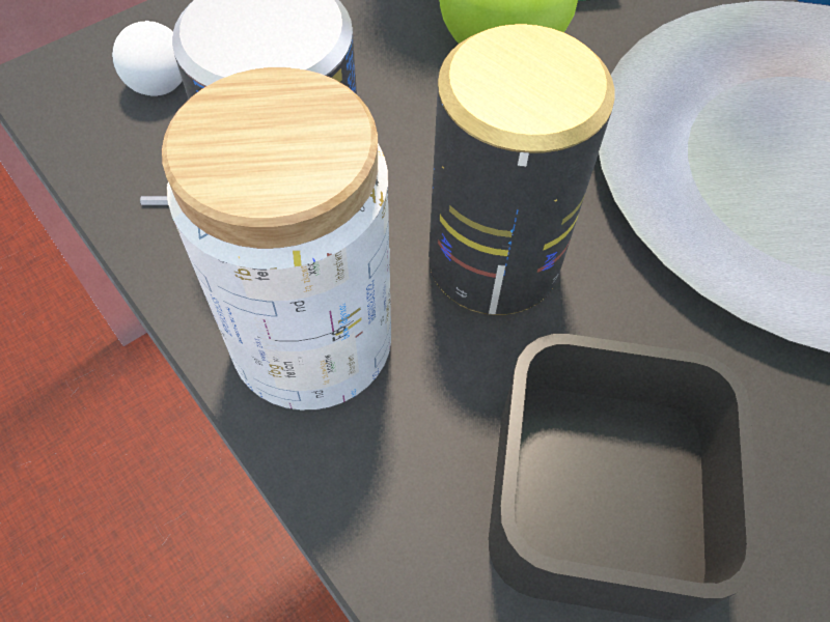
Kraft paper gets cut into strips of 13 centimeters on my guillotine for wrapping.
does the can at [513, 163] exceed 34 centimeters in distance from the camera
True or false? False
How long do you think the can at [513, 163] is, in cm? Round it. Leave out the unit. 13
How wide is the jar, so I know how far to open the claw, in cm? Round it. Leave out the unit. 7
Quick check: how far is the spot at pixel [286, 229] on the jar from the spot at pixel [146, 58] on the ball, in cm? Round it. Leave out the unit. 24
